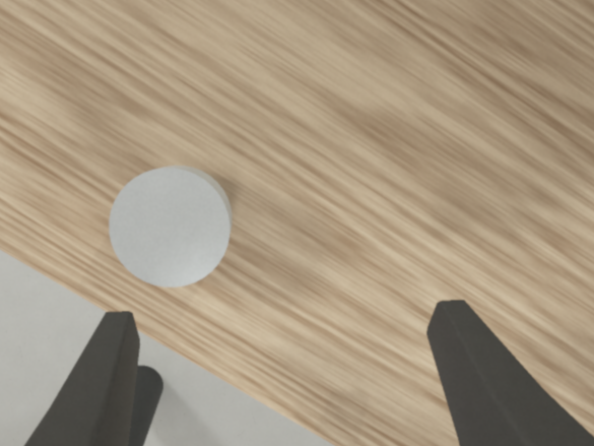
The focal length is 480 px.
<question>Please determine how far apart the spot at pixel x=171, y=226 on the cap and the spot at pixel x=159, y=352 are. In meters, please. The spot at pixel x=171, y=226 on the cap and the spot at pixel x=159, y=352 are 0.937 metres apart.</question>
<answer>0.937</answer>
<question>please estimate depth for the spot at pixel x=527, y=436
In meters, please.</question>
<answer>0.087</answer>
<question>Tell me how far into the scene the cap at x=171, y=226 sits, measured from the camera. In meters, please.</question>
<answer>0.119</answer>
